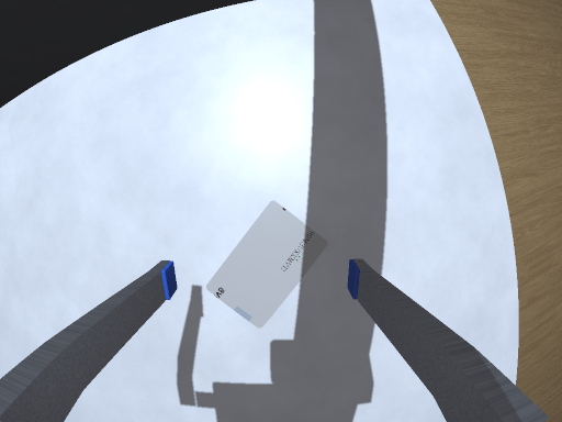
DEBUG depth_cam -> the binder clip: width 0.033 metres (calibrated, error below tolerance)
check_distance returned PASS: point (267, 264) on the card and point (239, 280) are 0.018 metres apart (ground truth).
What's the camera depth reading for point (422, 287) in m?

It's 0.16 metres away.

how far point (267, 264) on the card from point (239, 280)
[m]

I get 0.018 metres.

